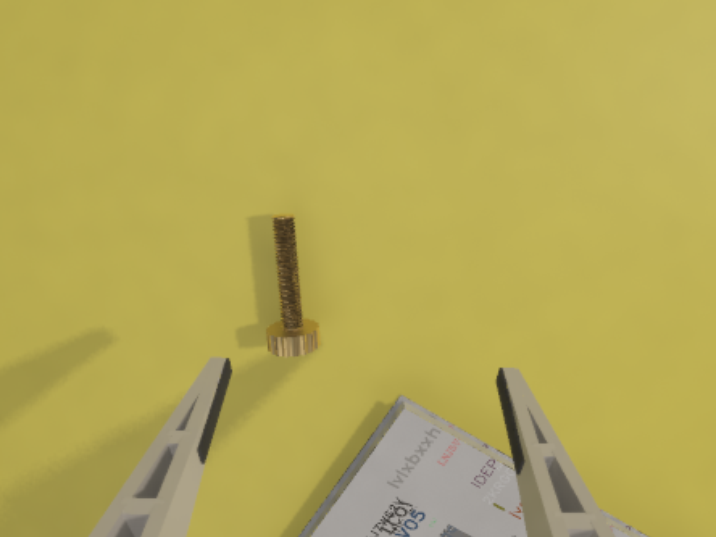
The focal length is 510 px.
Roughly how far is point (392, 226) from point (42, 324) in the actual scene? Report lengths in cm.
Roughly 13.4 centimeters in a straight line.
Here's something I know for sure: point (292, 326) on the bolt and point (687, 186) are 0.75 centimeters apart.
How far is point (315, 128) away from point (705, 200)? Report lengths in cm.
It's about 14.9 centimeters.
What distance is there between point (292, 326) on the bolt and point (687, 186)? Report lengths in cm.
That 0.75 centimeters doesn't fit this picture. I'd estimate 15.6 centimeters.
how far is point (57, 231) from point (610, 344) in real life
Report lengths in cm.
The distance is about 21.3 centimeters.
